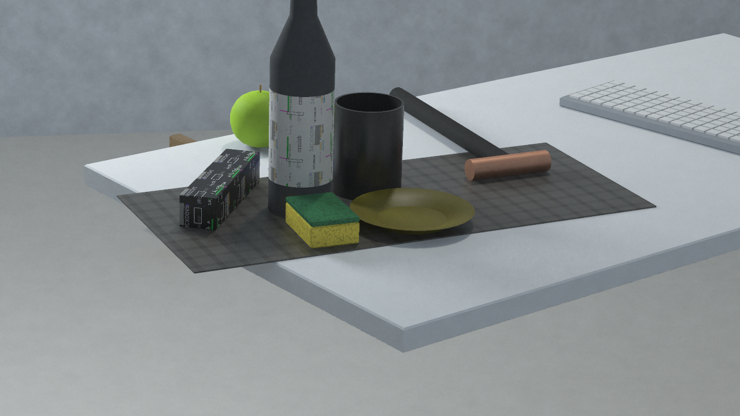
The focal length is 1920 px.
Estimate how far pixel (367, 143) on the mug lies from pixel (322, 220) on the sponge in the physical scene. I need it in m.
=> 0.17 m
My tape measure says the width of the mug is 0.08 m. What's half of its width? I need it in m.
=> 0.04 m
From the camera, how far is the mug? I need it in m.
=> 2.21 m
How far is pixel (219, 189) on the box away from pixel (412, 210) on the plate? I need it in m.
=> 0.22 m
